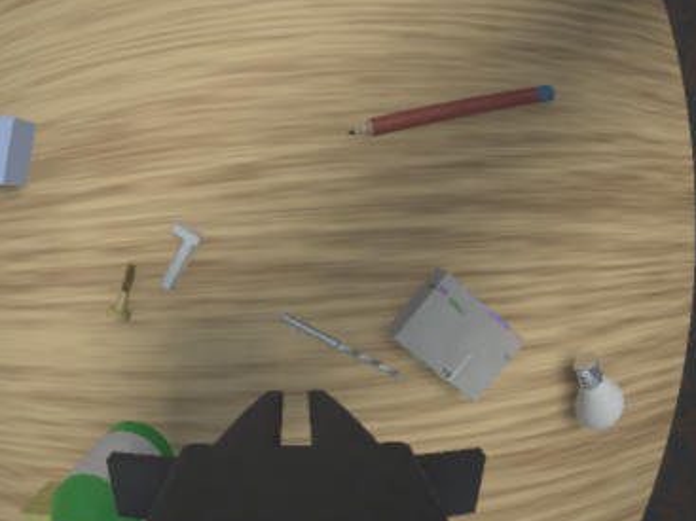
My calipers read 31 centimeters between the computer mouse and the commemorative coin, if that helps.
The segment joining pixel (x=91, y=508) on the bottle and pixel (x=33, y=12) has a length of 30 centimeters.
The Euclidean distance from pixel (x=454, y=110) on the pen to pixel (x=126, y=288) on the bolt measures 20 centimeters.
